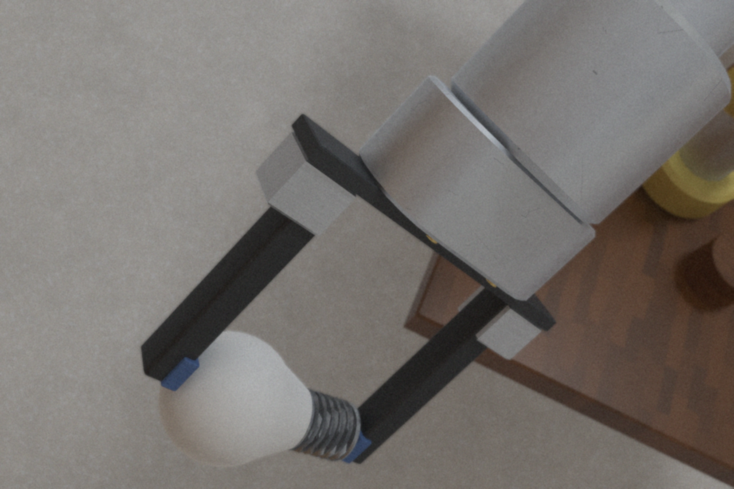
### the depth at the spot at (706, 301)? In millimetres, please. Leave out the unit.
573

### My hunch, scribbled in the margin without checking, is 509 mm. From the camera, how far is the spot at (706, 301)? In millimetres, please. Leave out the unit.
573

